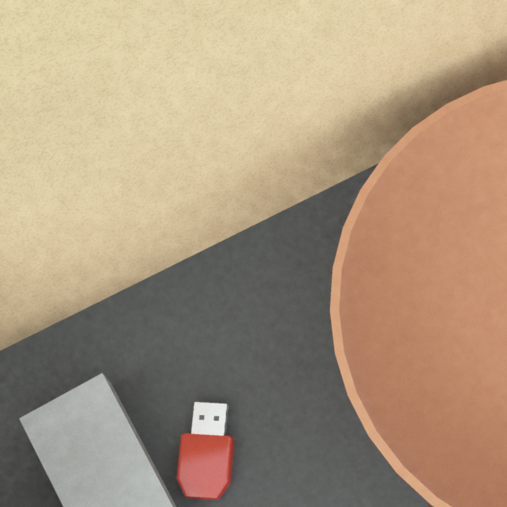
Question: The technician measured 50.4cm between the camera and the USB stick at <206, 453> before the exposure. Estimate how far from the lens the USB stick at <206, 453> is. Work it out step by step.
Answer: Depth = 50.4 cm (your figure)
There's nothing to calculate: the depth is 50.4 cm.
